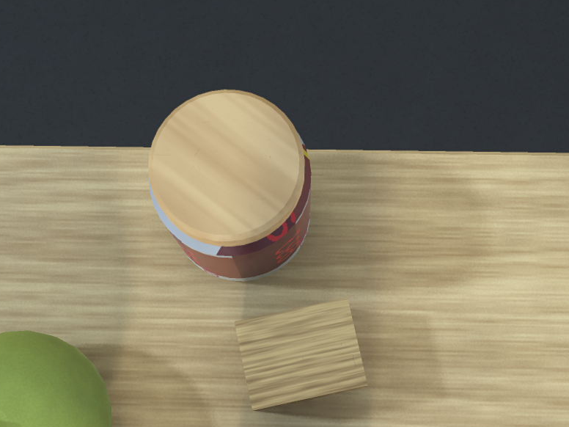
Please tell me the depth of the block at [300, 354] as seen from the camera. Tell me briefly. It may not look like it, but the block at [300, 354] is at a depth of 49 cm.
Depth: 49 cm.
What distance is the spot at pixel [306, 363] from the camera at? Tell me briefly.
48.9 cm.
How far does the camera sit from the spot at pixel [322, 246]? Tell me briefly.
That's 55.5 cm.
